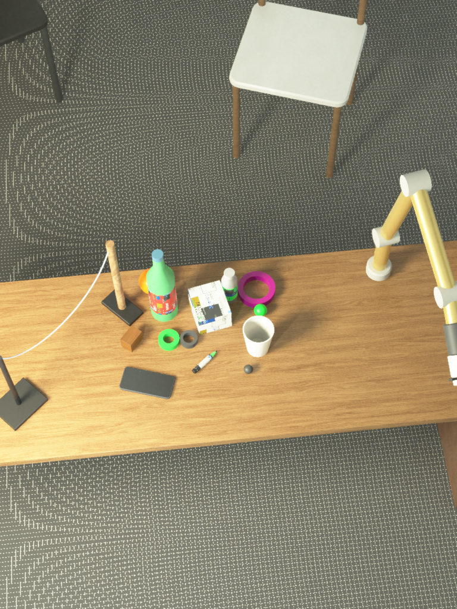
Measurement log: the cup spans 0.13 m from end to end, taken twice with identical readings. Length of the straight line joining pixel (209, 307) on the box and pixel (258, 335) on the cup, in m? 0.18 m
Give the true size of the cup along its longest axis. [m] 0.13 m
